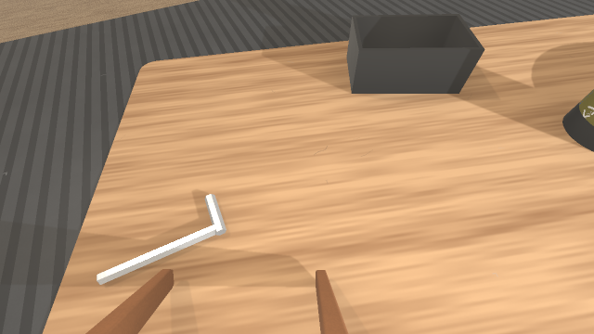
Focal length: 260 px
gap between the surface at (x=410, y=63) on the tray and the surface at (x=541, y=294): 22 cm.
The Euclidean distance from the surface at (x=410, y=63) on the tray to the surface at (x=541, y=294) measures 22 cm.
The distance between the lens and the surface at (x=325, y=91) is 30.4 cm.
